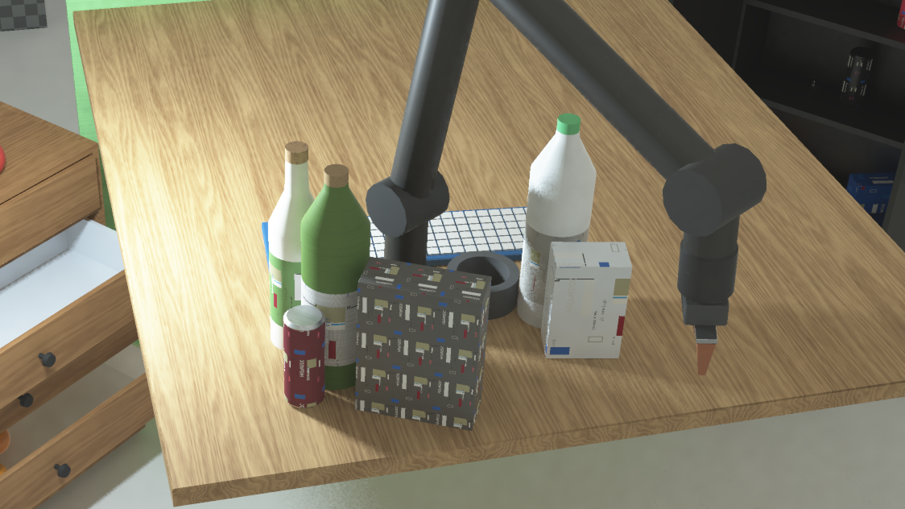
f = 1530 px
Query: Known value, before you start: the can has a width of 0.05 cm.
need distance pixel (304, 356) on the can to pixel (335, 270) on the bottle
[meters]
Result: 0.12 m
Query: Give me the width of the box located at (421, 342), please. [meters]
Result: 0.16 m
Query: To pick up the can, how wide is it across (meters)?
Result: That 0.05 cm doesn't fit this picture. I'd estimate 0.05 m.
